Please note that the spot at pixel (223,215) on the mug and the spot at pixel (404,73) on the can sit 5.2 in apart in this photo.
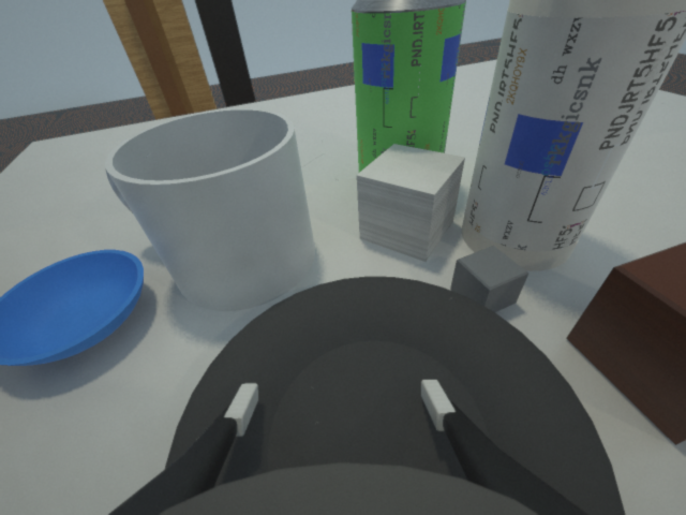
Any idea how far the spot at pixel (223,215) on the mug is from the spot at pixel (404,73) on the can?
5.2 in

